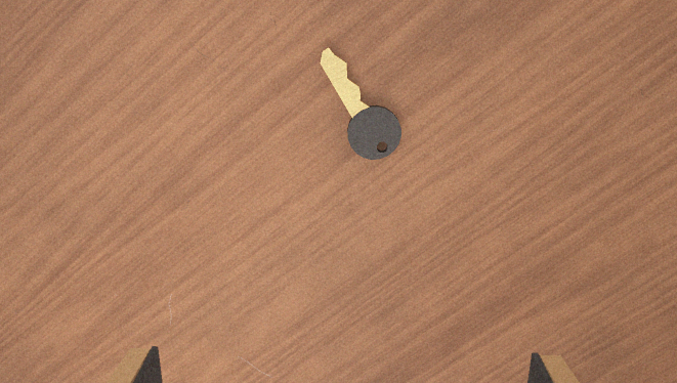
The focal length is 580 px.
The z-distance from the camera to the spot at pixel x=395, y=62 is 20.2 centimetres.
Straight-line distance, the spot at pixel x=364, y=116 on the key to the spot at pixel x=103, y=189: 10.1 centimetres.
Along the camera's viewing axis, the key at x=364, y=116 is 20.5 centimetres out.
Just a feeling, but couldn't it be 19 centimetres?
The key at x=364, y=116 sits 20.5 centimetres from the camera.
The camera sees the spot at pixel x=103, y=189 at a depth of 21.7 centimetres.
